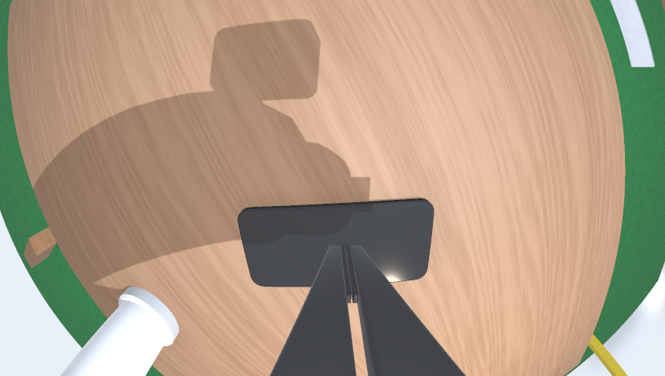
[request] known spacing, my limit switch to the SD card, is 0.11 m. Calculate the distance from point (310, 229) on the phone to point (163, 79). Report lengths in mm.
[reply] 177
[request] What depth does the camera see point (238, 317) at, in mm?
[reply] 232
